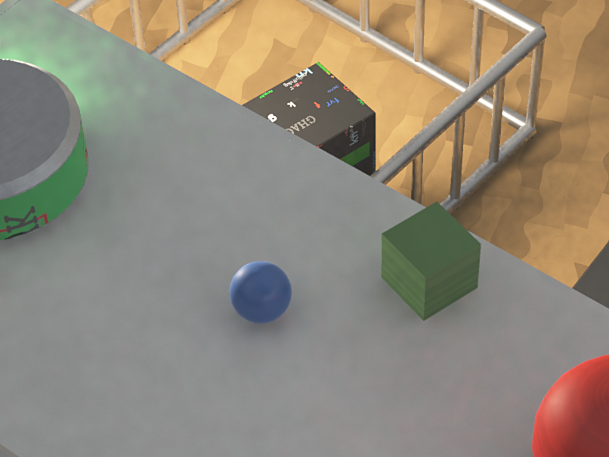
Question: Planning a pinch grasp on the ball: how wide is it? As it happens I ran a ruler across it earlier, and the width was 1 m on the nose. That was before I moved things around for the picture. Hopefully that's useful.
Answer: That 1 m doesn't fit this picture. I'd estimate 1 inch.

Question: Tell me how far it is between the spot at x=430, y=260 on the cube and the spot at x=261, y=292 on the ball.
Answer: I'd say 2.8 inches.

